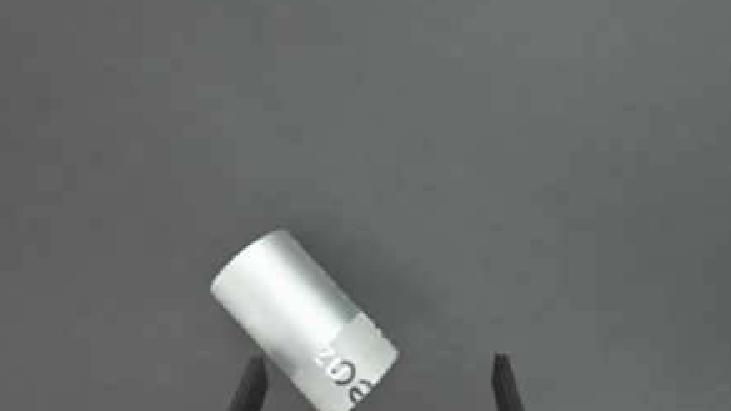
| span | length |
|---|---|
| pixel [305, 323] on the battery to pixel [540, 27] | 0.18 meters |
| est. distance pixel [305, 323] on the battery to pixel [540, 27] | 0.18 meters. |
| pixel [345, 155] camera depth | 0.224 meters. |
